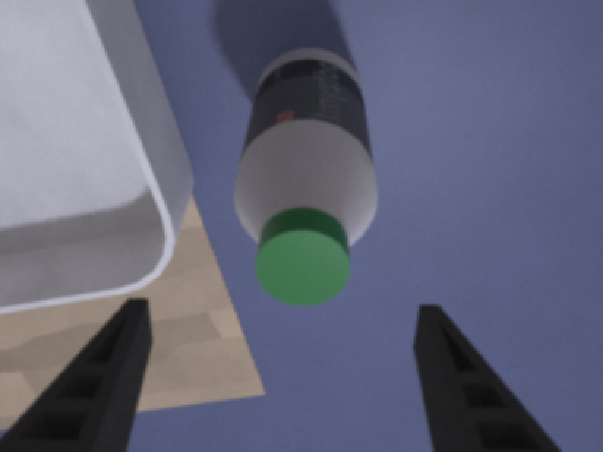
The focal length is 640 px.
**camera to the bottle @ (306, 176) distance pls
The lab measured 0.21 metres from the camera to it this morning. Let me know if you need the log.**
0.21 metres

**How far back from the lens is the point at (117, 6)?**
0.262 metres

